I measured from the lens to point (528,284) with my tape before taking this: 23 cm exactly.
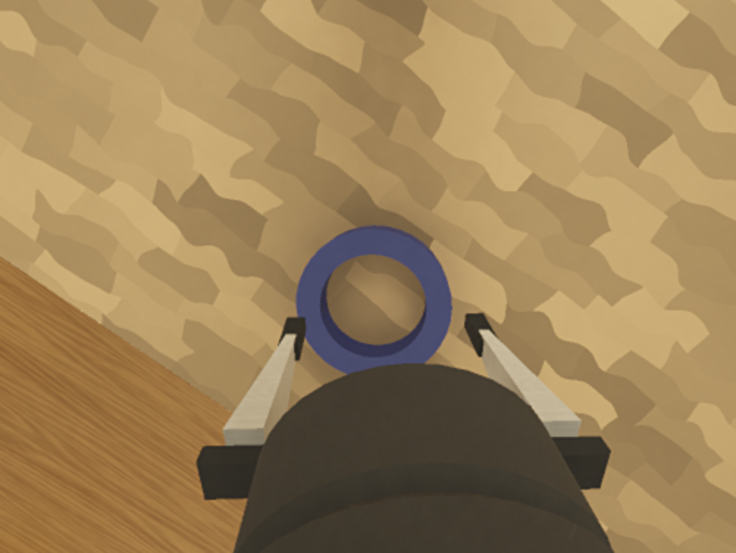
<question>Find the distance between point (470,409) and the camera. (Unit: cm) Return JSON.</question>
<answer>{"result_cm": 5.8}</answer>
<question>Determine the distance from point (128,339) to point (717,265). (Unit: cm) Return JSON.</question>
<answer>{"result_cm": 33.8}</answer>
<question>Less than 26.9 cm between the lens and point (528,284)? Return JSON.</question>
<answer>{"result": true}</answer>
